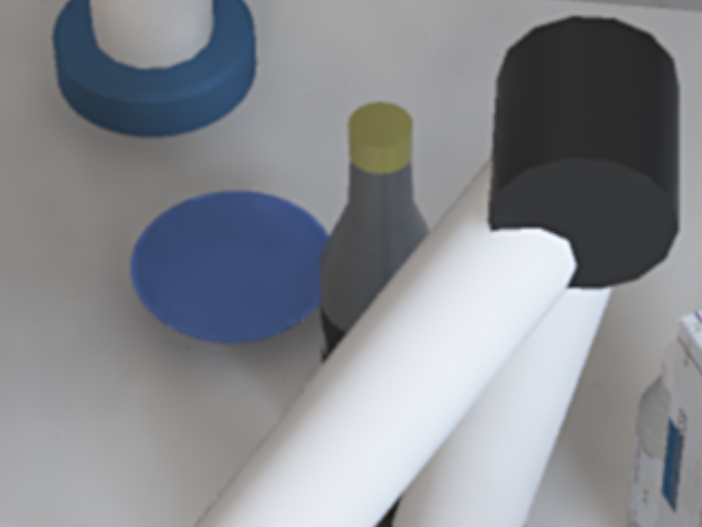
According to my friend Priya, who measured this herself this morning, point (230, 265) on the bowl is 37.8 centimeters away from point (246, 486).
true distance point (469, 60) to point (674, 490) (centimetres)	32.6
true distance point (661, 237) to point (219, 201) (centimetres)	42.9
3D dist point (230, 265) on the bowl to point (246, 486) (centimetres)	37.8
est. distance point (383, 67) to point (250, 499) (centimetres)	49
